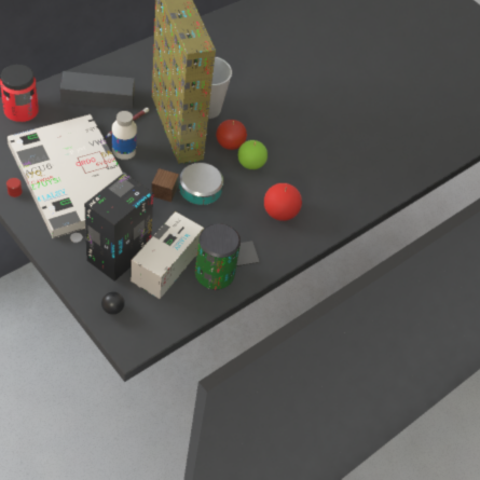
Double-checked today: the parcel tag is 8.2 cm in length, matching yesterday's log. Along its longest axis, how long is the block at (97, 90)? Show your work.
Depth ≈ 185.7 cm
Edge pixels: (60, 86), (133, 93)
Span in pixels = √((133 − 60)² + (93 − 86)²) = 73 px
Focal length ≈ 900 px
Physical span = depth × span in pixels ÷ focal length = 185.7 × 73 ÷ 900 = 15.1 cm
